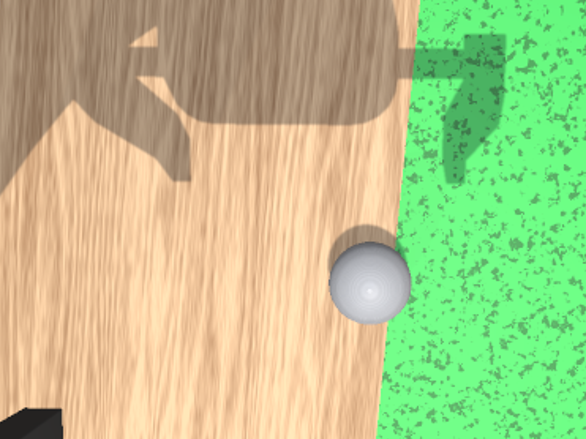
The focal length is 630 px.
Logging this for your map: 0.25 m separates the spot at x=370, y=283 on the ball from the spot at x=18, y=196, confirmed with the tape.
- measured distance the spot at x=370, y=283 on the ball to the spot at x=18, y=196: 0.25 m
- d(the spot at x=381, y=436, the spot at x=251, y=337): 0.115 m
